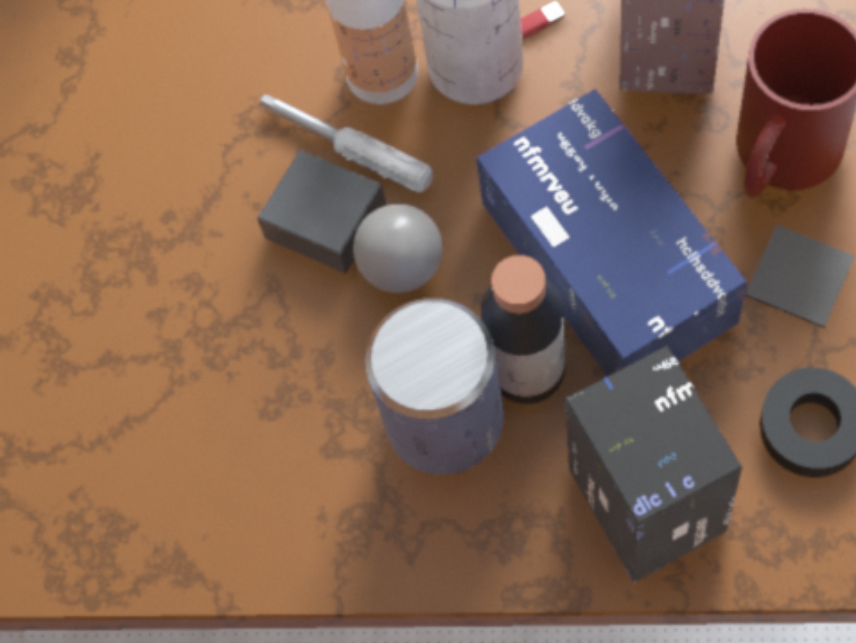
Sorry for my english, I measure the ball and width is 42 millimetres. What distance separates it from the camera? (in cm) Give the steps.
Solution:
Physical size ≈ 4.2 cm (as stated)
Edge pixels: (366, 279), (427, 218)
Size in pixels = √((427 - 366)² + (279 - 218)²) = 86 px
Focal length ≈ 1670 px
Distance = focal length · physical size / size in pixels = 1670 · 4.2 / 86 = 81.6 cm
